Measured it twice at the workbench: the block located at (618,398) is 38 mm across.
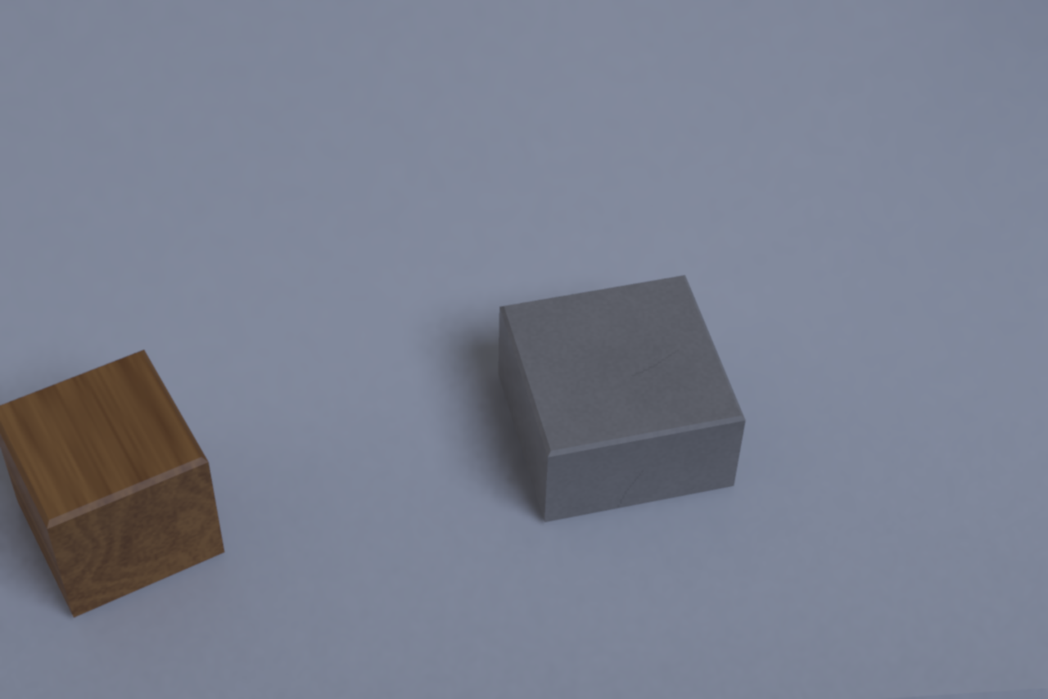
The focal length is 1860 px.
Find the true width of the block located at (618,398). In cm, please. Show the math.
Real size ~ 3.8 cm (given)
Answer: 3.8 cm
